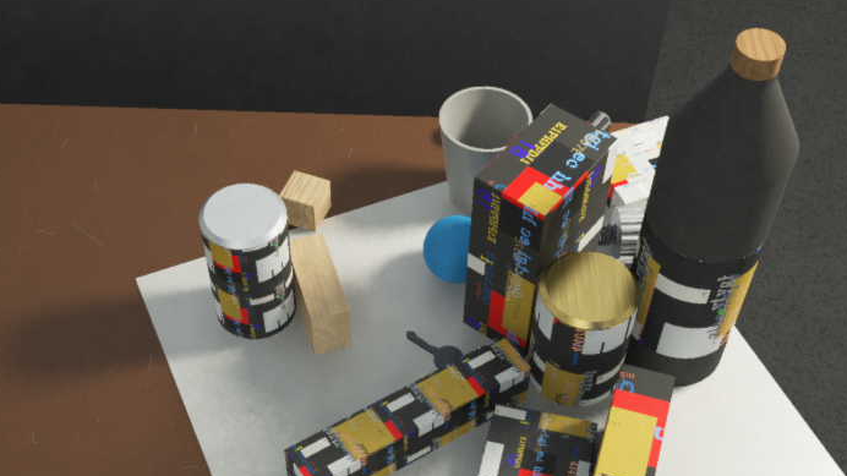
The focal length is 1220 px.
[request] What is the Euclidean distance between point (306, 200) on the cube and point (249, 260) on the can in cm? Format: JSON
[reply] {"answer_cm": 14.9}
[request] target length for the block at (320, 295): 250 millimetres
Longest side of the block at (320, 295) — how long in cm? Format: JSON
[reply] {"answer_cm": 9.6}
